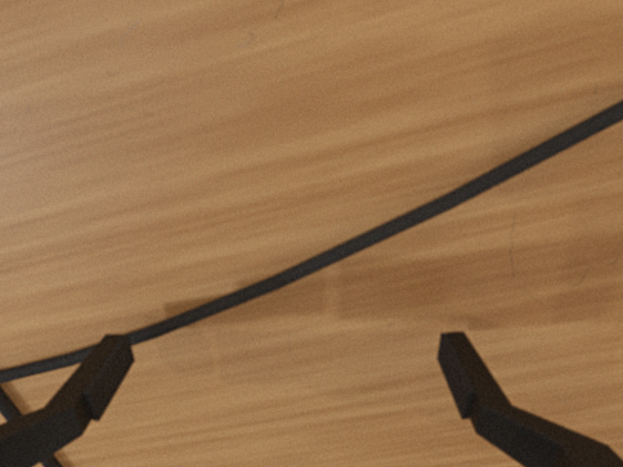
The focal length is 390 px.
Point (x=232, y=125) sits 11 cm from the camera.
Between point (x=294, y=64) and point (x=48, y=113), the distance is 7 cm.
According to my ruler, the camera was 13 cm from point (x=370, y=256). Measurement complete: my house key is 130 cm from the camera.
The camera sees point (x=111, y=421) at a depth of 16 cm.
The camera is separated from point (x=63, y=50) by 11 cm.
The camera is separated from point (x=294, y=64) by 11 cm.
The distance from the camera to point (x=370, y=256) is 13 cm.
